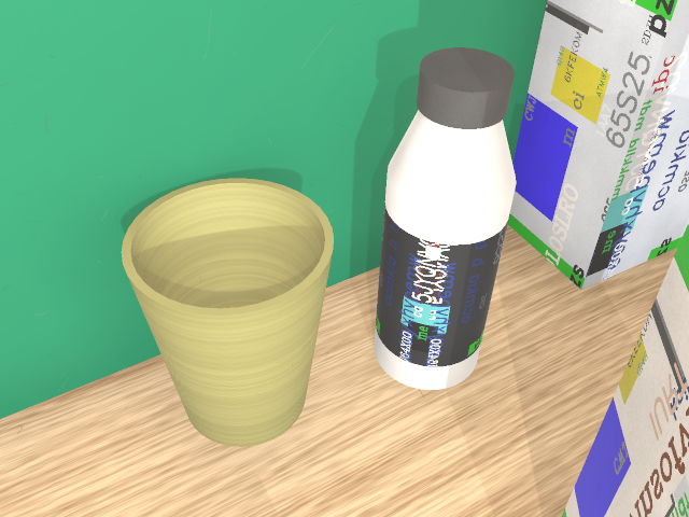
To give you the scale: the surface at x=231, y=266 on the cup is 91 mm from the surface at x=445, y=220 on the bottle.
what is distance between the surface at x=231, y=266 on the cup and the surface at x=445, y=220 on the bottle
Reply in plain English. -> It comes to 91 mm.
